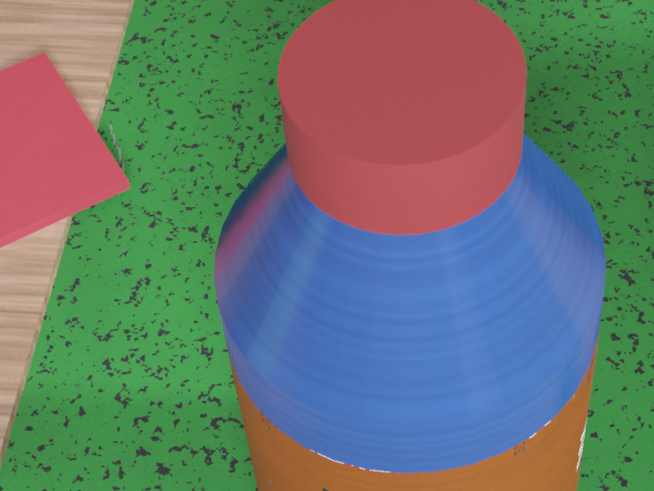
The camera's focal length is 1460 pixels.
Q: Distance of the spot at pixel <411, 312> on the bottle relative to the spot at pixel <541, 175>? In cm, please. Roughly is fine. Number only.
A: 3
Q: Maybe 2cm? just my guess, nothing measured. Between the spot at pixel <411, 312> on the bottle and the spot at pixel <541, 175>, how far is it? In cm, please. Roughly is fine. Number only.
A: 3
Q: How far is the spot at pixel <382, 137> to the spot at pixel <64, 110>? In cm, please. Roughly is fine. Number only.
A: 18
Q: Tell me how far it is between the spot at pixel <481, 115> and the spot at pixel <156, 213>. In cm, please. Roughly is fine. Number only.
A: 16
